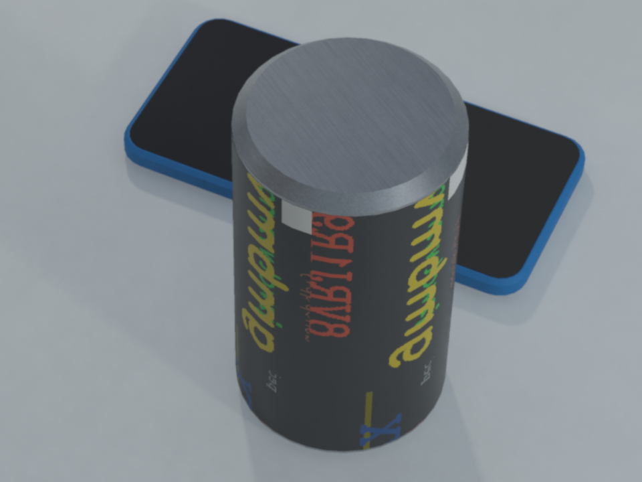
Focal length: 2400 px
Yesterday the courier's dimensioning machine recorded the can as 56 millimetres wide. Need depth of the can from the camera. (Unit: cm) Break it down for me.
Physical size ≈ 5.6 cm (as stated)
Endpoints: (233, 245), (457, 245)
Size in pixels = 457 − 233 = 224 px
Distance = focal length × physical size / size in pixels = 2400 × 5.6 / 224 = 60.0 cm
